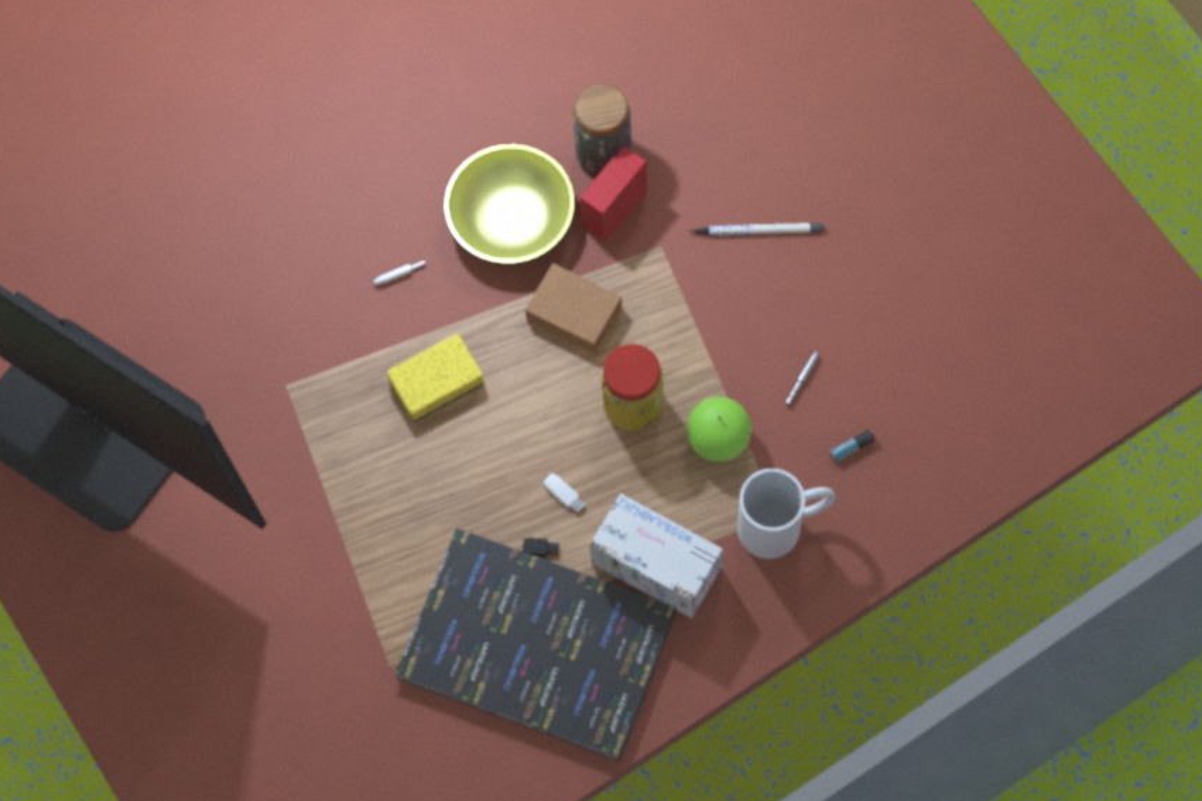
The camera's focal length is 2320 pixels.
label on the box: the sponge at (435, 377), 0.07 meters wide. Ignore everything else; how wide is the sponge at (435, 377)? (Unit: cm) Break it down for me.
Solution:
True size = 7.0 cm (given)
There's nothing to calculate: the width is 7.0 cm.
